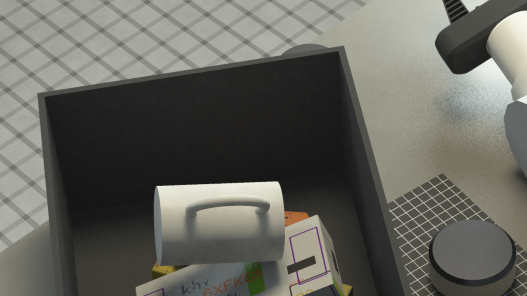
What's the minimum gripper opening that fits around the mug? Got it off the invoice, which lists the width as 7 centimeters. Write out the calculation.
Physical size = 7.0 cm (your figure)
No estimate is needed, so the answer is 7.0 cm.
